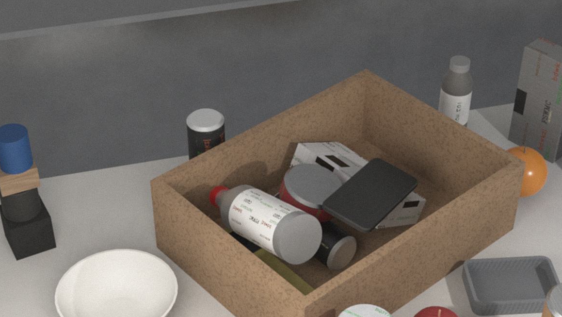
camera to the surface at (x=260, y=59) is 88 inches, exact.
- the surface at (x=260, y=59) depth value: 88 inches
